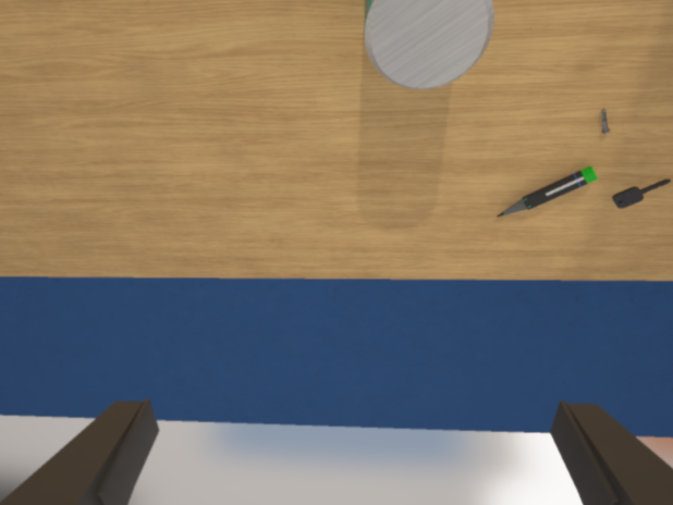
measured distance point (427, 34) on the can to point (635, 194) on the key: 37.4 cm
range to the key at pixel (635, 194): 48.9 cm
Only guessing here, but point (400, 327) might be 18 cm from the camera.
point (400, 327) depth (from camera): 259 cm
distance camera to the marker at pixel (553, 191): 47.7 cm
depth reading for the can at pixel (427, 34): 25.1 cm
